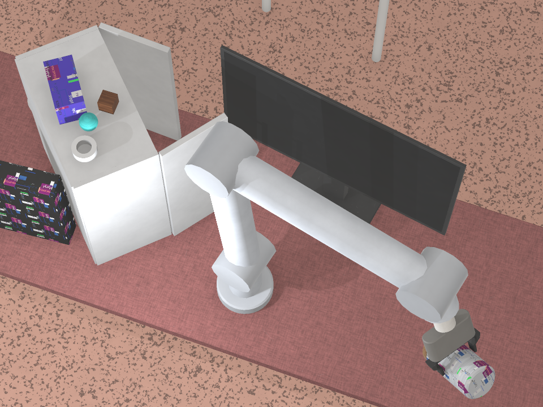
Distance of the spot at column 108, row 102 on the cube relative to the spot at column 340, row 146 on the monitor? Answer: 0.52 m
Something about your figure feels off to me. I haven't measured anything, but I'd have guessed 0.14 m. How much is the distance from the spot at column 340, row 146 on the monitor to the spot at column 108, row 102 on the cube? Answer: 0.52 m
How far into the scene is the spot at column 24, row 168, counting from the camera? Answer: 3.02 m
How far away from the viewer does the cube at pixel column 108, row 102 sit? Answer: 2.88 m
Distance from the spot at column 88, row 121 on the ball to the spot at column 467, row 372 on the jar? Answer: 0.93 m
